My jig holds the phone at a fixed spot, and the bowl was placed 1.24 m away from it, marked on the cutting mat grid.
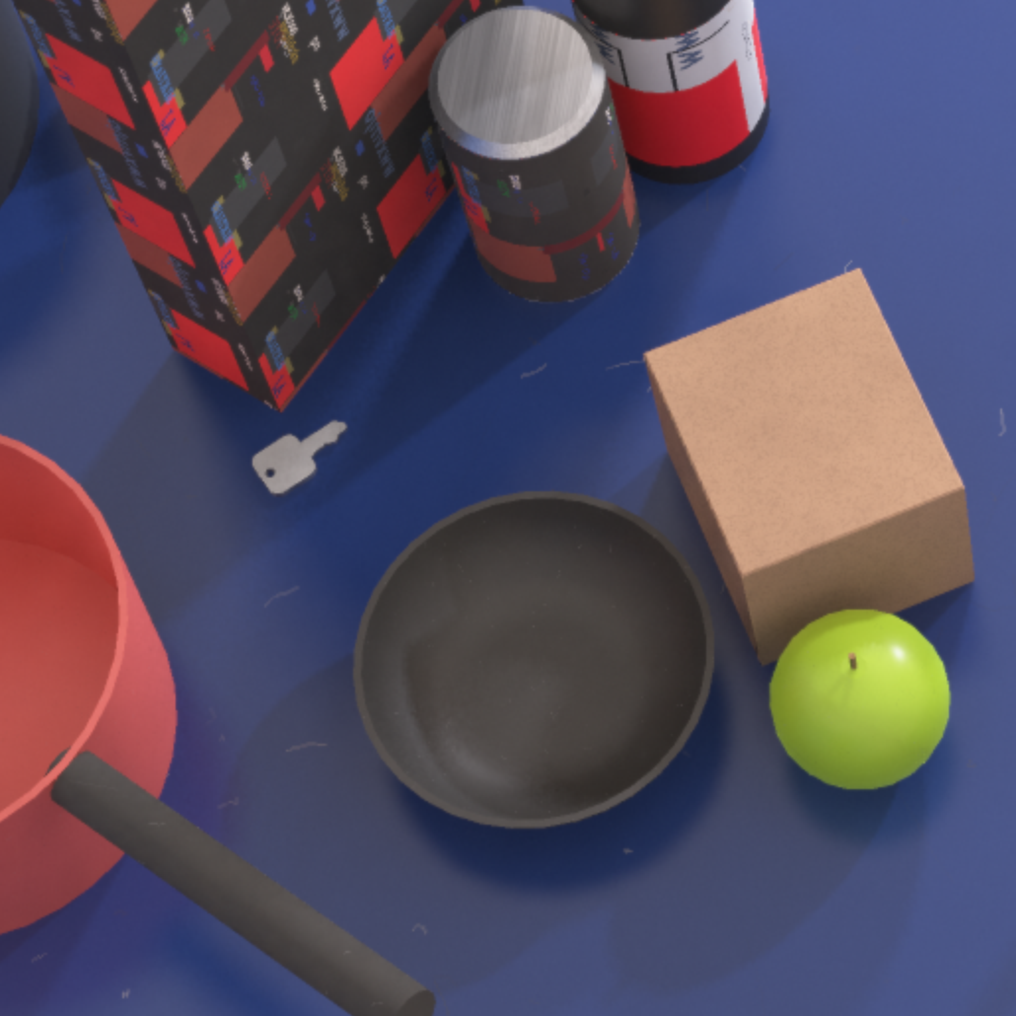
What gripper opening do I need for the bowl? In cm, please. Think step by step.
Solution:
Distance from the camera ~ 124.0 cm (your figure)
Opposite edges: (354, 659), (713, 659)
Size in pixels = 713 - 354 = 359 px
Focal length ~ 4240 px
Real size = distance from the camera * size in pixels / focal length = 124.0 * 359 / 4240 = 10.5 cm
